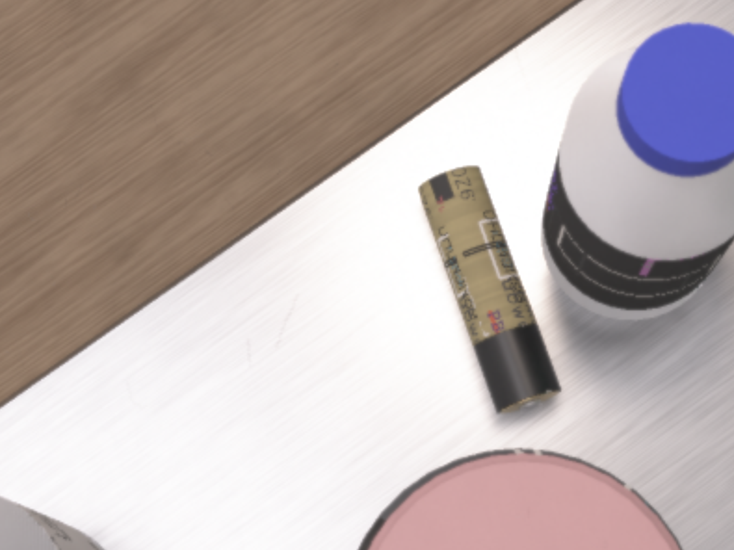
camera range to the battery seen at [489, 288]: 52 cm
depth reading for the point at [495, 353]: 51 cm
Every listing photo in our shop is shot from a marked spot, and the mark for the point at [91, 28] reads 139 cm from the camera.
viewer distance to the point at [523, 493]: 42 cm
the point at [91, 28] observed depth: 139 cm
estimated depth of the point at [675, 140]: 40 cm
